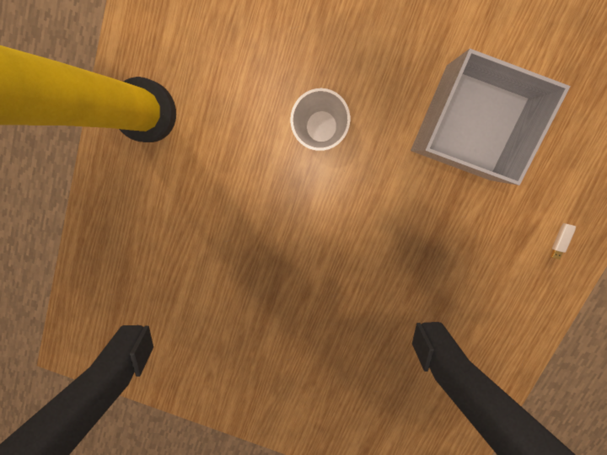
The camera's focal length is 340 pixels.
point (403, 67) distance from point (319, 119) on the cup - 13.3cm
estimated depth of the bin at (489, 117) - 47cm
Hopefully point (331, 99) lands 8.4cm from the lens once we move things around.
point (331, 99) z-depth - 40.7cm
